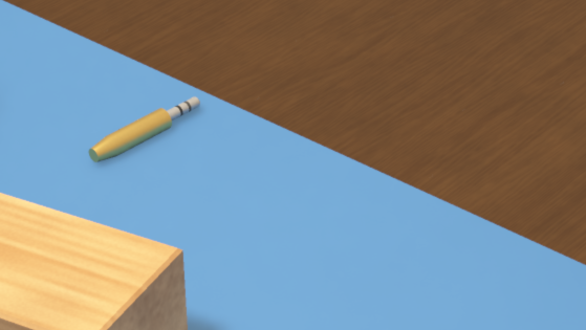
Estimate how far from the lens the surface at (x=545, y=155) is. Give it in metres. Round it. 2.24 meters, roughly.
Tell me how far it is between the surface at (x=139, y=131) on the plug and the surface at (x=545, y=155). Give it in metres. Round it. Roughly 1.72 meters in a straight line.
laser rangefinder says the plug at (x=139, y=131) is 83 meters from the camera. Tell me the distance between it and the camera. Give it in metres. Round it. About 0.56 meters, going by the photo. Is 83 meters a typo?
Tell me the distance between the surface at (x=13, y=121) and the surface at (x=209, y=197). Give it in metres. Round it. About 0.08 meters, straight-line.
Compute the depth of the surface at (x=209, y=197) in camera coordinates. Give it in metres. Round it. The surface at (x=209, y=197) sits about 0.54 meters away.
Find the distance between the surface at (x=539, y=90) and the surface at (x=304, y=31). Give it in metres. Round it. The distance is about 0.34 meters.
